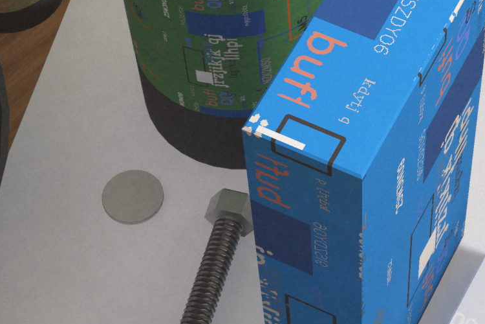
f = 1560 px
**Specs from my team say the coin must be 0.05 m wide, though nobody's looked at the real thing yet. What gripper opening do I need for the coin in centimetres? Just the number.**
2.5

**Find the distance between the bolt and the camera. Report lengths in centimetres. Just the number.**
60.9

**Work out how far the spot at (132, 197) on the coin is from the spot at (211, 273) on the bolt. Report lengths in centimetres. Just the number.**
5.6

